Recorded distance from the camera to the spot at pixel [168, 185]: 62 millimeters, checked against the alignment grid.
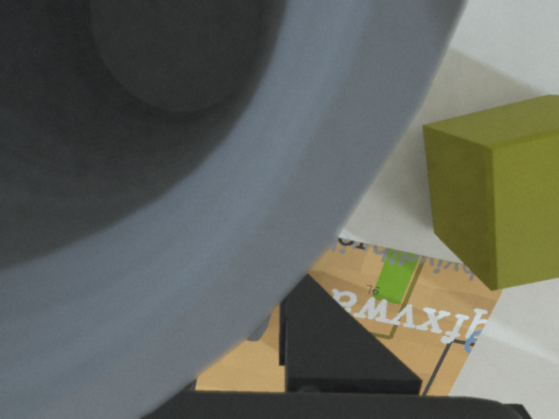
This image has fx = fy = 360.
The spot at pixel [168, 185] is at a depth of 62 millimeters.
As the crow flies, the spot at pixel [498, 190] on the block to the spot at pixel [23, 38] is 143 millimeters.
